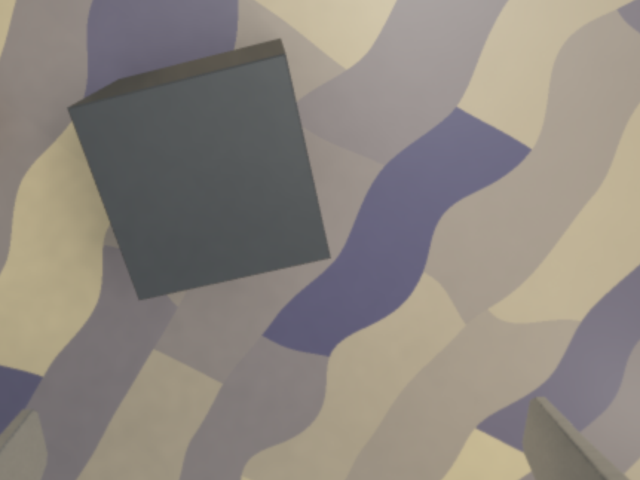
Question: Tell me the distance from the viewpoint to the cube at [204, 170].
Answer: 13.9 centimeters

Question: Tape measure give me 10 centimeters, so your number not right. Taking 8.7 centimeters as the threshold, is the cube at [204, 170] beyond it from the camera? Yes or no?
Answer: Yes

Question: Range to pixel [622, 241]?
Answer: 15.4 centimeters

